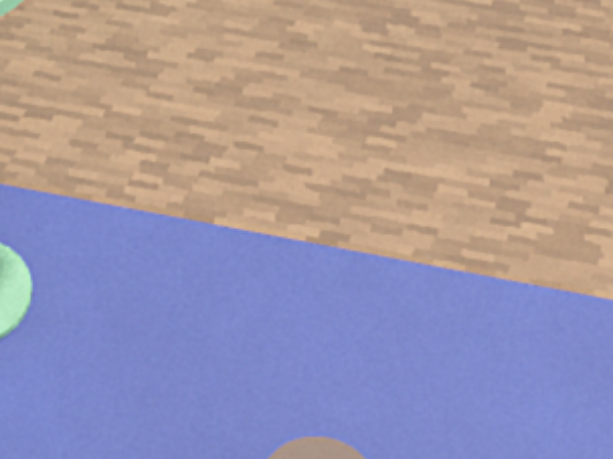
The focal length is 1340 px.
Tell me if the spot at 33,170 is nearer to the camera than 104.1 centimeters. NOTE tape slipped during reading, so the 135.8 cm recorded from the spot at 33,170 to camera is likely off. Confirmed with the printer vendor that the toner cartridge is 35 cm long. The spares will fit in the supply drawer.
nope
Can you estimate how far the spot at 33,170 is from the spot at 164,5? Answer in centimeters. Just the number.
31.7
